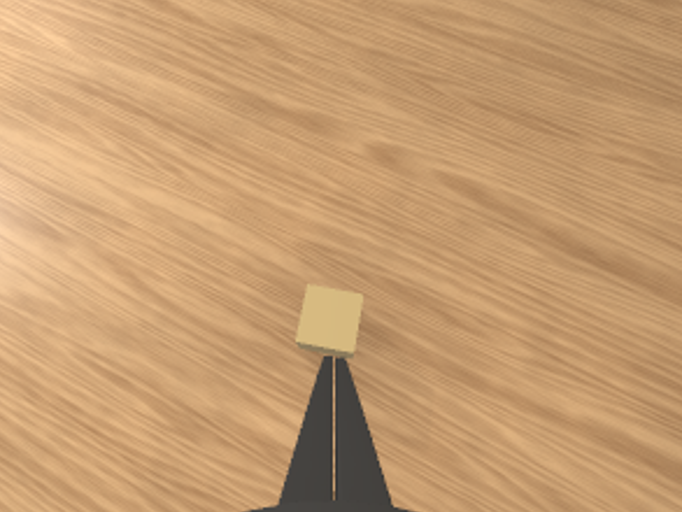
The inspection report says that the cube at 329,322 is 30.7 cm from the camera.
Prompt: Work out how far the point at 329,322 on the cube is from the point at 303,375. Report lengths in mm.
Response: Approximately 50mm.

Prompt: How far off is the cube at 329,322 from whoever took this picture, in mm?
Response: 307mm.

